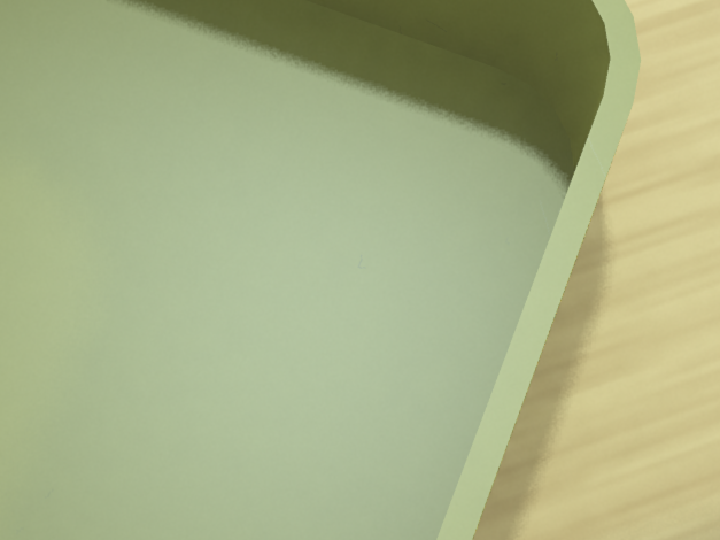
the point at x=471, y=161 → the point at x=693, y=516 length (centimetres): 8.2
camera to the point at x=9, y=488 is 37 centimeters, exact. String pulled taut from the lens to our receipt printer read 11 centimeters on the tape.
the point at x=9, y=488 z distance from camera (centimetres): 37
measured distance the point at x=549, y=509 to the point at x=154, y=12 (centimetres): 12
